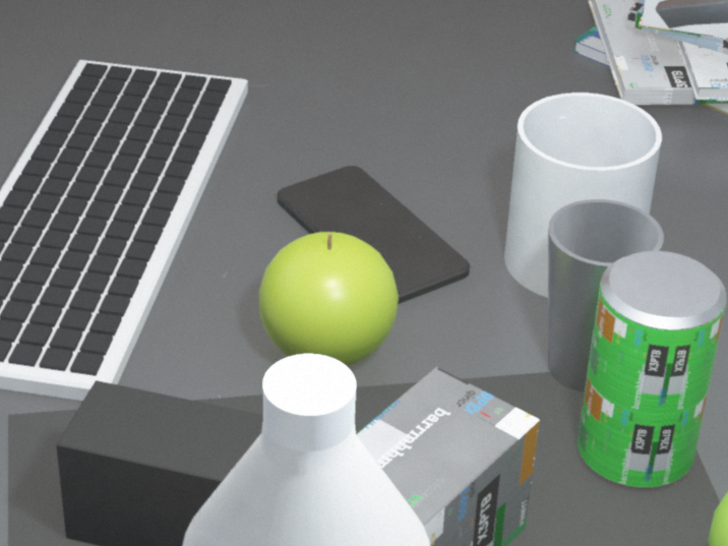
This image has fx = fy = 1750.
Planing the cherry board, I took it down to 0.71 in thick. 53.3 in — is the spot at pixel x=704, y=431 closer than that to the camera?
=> Yep.
